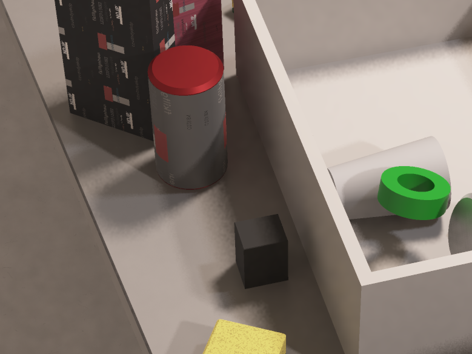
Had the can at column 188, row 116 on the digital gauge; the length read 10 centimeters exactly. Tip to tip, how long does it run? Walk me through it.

Physical size ≈ 10.0 cm (your figure)
No estimate is needed, so the answer is 10.0 cm.
